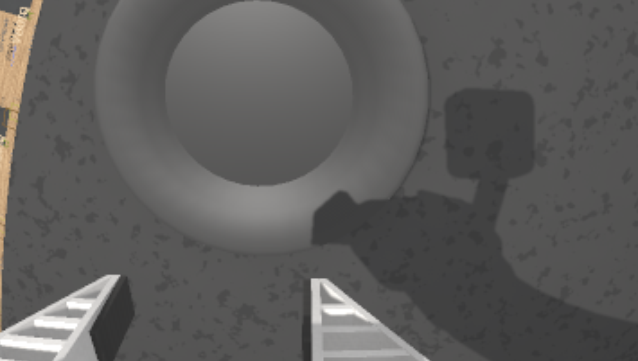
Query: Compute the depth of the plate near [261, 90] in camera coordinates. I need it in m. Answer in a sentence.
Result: The z-distance from the camera to the plate near [261, 90] is 0.312 m.
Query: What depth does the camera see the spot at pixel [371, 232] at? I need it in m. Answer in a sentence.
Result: The depth of the spot at pixel [371, 232] is 0.347 m.
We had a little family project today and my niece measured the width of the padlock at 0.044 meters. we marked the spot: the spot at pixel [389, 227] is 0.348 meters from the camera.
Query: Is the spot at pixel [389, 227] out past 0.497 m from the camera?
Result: no
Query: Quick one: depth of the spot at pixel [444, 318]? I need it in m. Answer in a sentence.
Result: The depth at the spot at pixel [444, 318] is 0.373 m.
